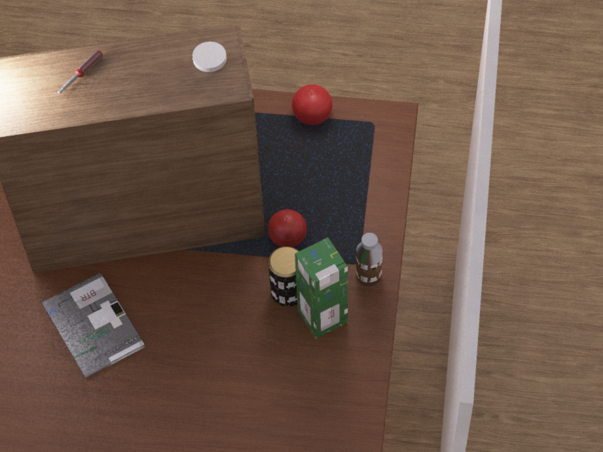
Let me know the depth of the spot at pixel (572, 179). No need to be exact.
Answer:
about 12 feet
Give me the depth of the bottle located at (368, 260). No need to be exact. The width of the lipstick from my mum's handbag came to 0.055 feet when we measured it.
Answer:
about 9 feet
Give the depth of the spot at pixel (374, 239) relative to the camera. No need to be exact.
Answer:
about 9 feet
